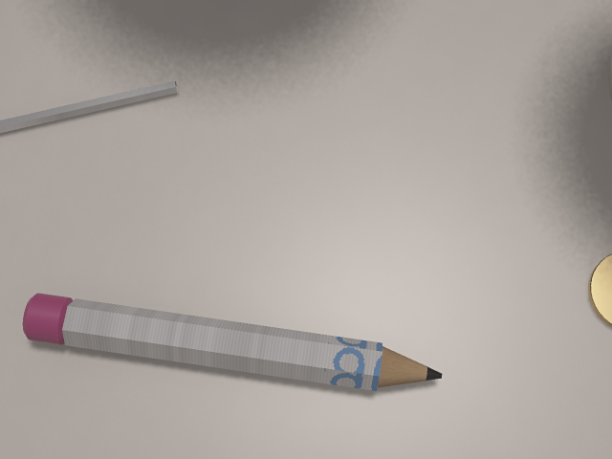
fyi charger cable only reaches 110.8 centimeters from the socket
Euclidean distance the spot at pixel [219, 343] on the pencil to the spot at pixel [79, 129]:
6.6 centimeters
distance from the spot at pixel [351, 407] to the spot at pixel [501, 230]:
5.4 centimeters
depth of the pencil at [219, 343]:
18.8 centimeters
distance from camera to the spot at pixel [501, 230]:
20.5 centimeters
